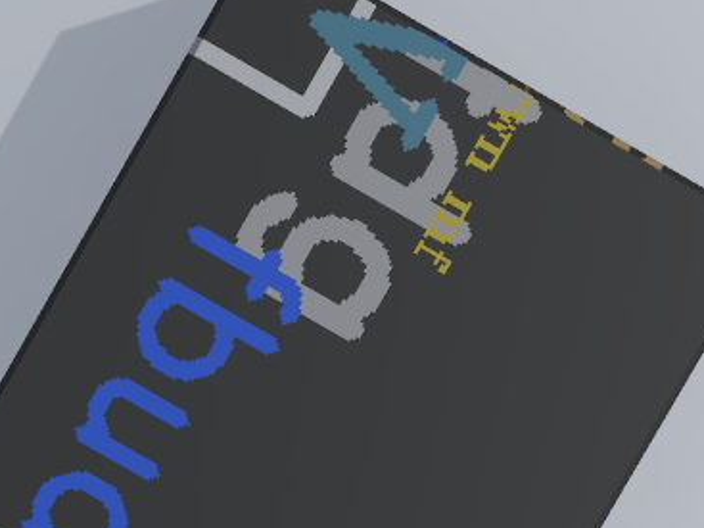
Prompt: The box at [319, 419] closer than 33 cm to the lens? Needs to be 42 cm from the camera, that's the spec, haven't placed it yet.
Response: Yes

